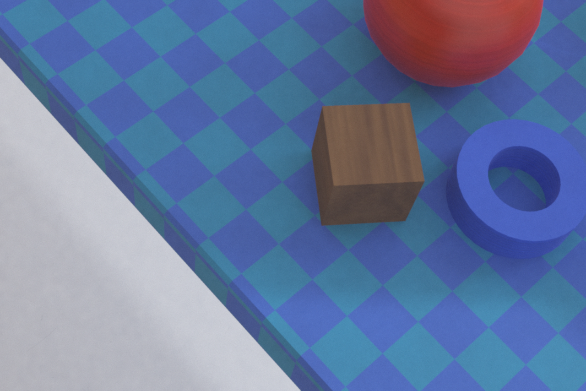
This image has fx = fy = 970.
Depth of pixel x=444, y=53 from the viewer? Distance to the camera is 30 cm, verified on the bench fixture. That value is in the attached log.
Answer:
30 cm, as you mentioned.
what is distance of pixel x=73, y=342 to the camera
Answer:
85.8 cm from the camera.
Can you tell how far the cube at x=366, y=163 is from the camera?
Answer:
28.7 cm.
